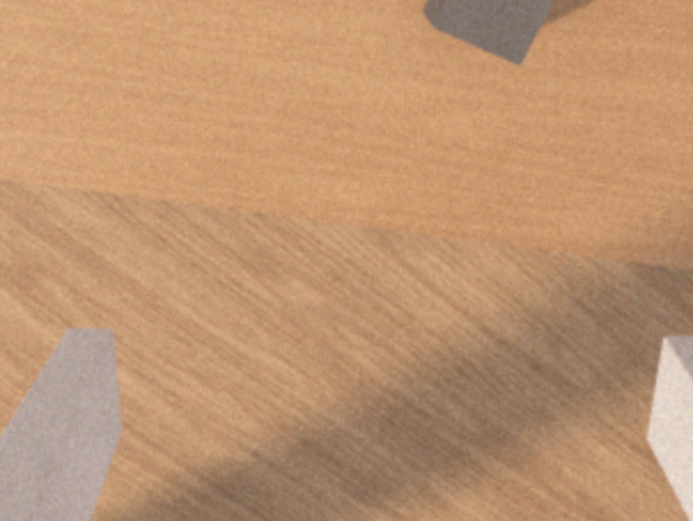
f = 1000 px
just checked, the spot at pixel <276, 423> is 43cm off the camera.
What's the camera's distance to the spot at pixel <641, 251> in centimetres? Depth: 40.3 cm.
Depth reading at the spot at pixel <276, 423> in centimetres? It's 43 cm, as stated.
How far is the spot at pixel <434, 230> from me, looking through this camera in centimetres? It's 39.6 cm away.
